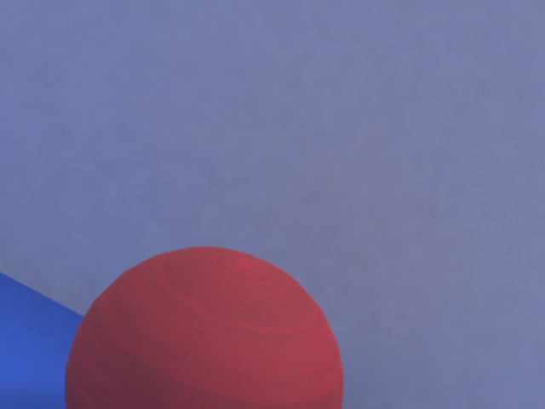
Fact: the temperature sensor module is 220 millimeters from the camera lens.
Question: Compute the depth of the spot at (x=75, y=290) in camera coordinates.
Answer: 469 millimeters

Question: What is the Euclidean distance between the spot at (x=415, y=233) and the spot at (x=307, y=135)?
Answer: 40 millimeters

